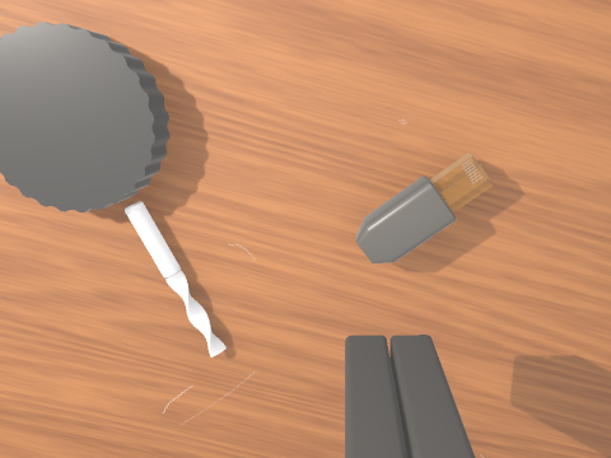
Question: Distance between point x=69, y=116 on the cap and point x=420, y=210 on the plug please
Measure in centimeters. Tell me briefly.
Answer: approx 11cm

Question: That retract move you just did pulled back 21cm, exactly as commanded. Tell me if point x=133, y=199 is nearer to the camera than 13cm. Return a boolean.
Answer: false

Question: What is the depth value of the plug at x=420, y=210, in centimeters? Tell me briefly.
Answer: 14cm.

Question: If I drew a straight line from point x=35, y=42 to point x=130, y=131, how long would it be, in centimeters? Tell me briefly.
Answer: Around 4cm, point to point.

